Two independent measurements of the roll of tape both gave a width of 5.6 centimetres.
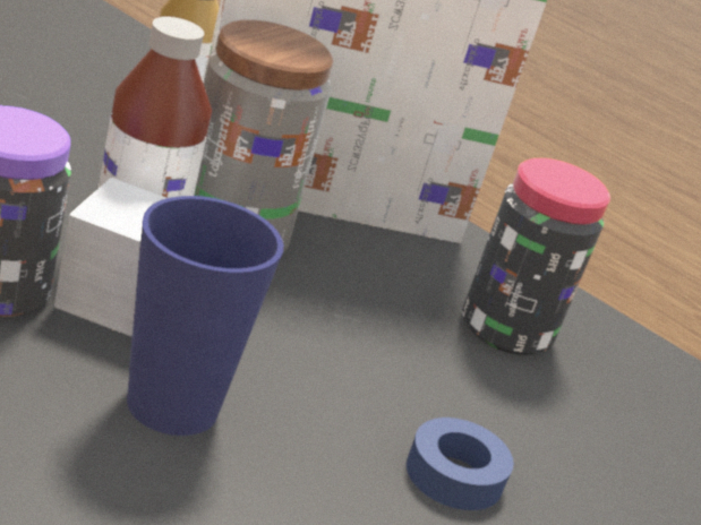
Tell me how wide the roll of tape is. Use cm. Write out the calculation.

Real size = 5.6 cm, as given
No estimate is needed, so the answer is 5.6 cm.
